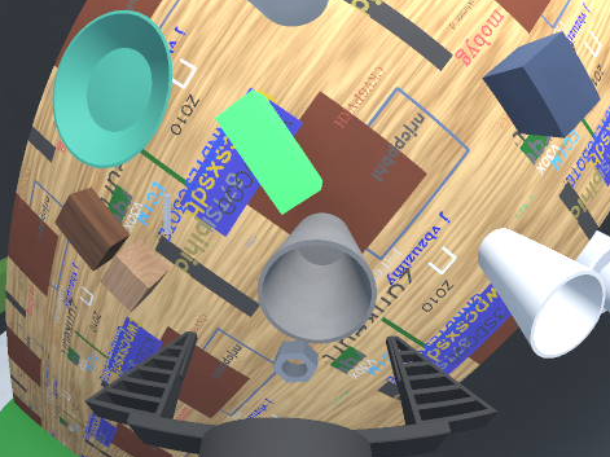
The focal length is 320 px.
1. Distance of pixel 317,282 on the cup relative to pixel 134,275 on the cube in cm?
Roughly 15.7 centimetres.
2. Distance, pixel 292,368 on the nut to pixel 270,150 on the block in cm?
Roughly 21.6 centimetres.
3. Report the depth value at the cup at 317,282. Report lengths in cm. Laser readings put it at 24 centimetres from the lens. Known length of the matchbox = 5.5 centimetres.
24 centimetres.
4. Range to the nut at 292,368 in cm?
Roughly 29.7 centimetres.
